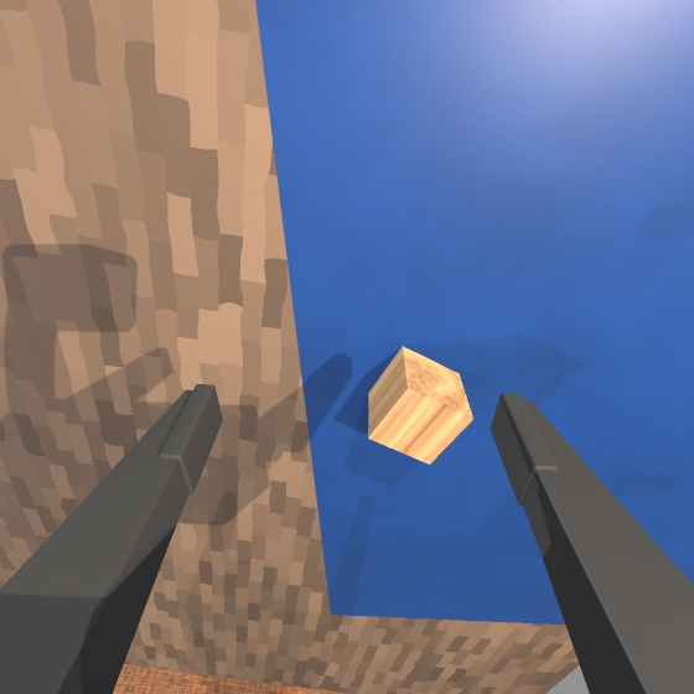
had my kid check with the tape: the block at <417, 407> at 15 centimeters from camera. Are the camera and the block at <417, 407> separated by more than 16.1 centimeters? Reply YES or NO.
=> NO
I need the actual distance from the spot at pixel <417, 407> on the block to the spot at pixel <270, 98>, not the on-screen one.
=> I get 11.7 centimeters.
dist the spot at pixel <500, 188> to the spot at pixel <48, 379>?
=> Straight line: 21.9 centimeters.
